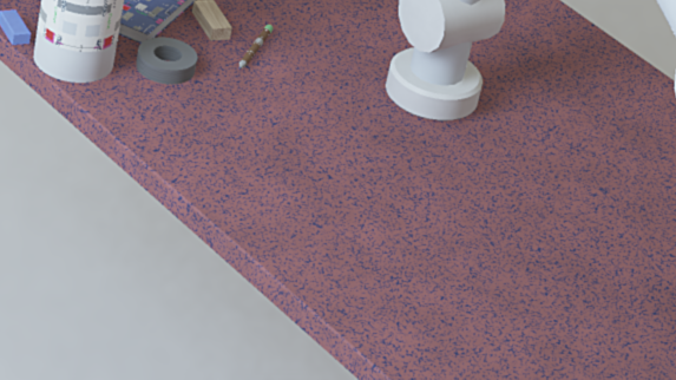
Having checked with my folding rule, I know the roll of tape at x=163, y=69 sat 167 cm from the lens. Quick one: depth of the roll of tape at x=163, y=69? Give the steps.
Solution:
Depth = 167.0 cm (your figure)
So the depth is 167.0 cm.
